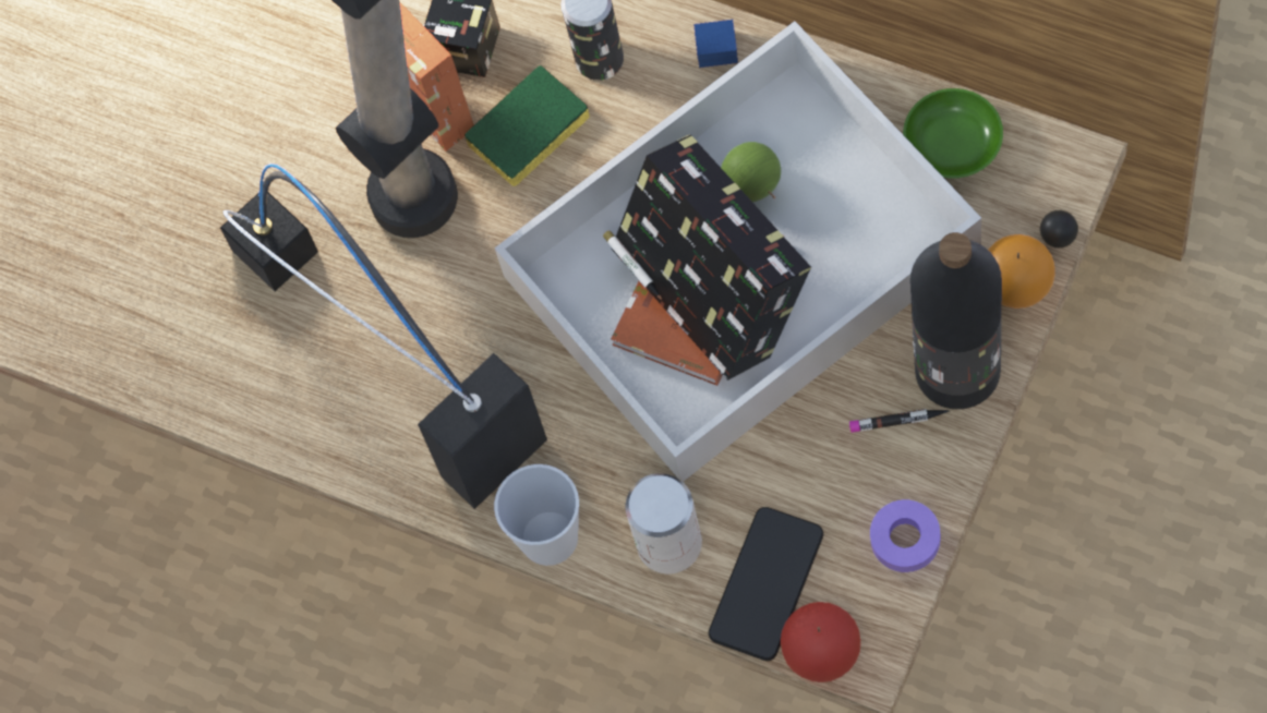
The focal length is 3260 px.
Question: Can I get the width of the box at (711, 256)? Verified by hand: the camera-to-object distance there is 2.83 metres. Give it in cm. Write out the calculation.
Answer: Depth = 283.0 cm (as stated)
Edges: (637, 178), (780, 335)
Size in the image = sqrt((780 - 637)^2 + (335 - 178)^2) = 212 px
Real size = depth * size in the image / focal length = 283.0 * 212 / 3260 = 18.4 cm
